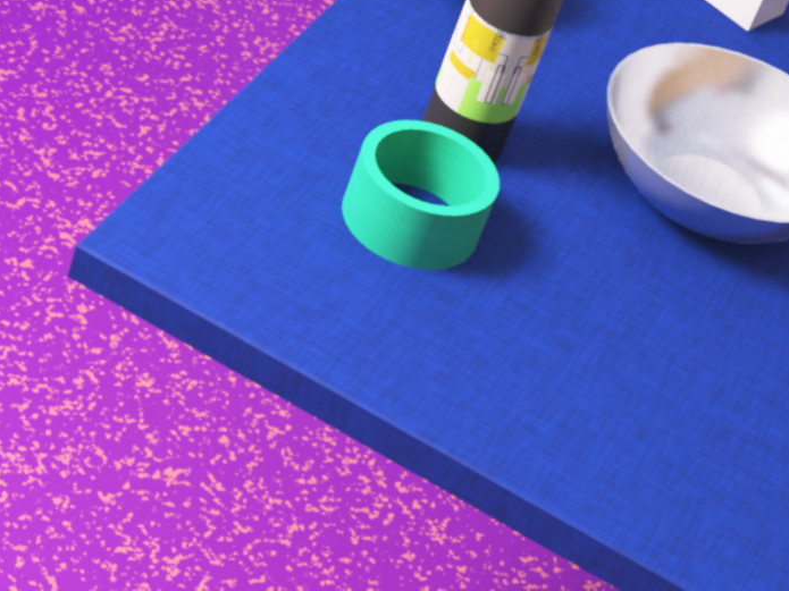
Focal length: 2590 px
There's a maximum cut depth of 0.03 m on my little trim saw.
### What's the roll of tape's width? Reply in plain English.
Something like 0.09 m.

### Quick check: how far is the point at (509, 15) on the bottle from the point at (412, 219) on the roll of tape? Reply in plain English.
It's about 0.15 m.

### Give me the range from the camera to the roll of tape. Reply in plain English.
Somewhere near 1.65 m.

